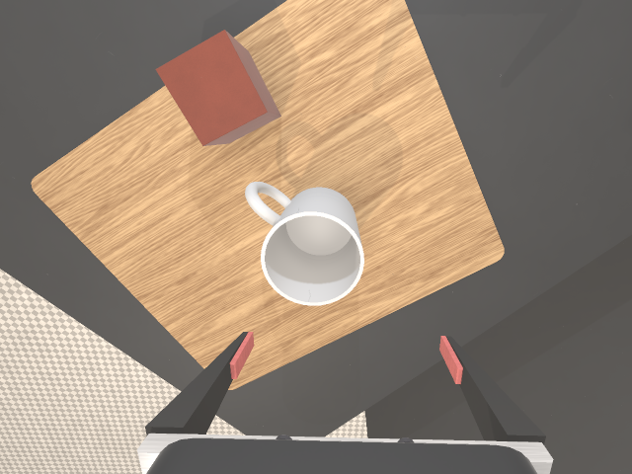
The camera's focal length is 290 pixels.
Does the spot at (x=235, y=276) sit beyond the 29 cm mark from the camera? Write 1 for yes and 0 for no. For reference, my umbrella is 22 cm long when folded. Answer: 1
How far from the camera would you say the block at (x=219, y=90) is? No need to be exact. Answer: About 23 cm
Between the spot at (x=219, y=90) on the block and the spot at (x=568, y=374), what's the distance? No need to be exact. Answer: About 65 cm
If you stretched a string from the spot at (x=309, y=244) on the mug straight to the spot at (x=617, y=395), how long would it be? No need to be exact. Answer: About 51 cm
